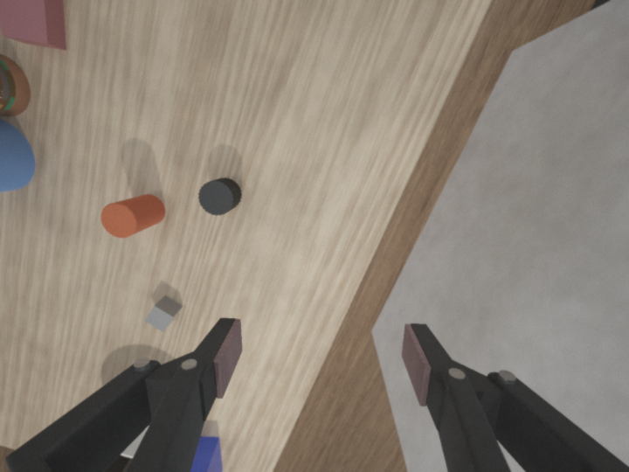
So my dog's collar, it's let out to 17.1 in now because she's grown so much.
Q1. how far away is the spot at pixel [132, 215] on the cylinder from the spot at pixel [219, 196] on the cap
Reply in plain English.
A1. 3.1 in or so.

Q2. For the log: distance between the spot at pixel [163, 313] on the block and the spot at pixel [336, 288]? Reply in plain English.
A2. It's about 7.7 in.

